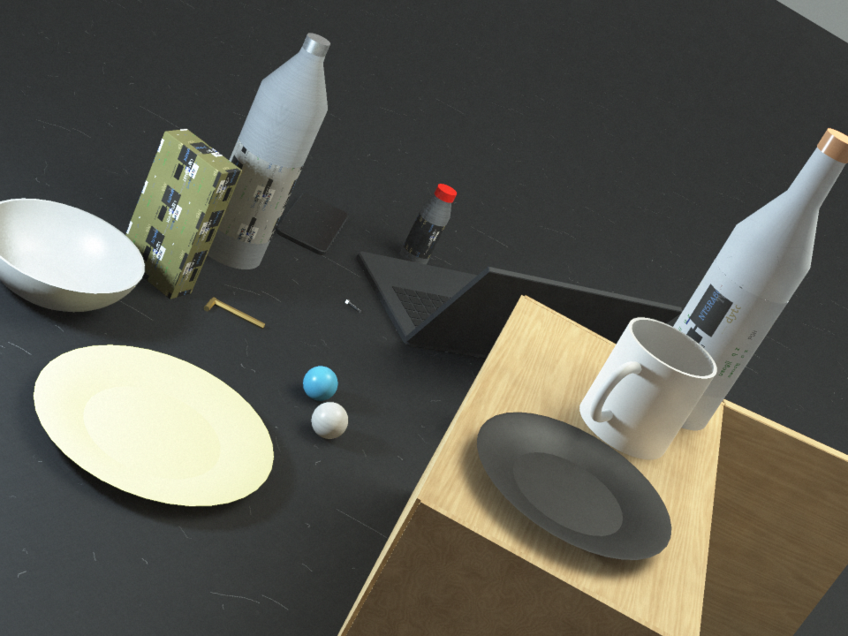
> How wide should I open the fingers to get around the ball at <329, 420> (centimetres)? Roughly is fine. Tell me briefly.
The width of the ball at <329, 420> is 4 centimetres.
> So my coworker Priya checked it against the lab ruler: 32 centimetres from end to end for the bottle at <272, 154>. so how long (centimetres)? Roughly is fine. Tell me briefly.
The overall length of the bottle at <272, 154> works out to 32 centimetres.
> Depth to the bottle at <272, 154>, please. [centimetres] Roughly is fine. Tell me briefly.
Measured from the camera, the bottle at <272, 154> is 167 centimetres away.
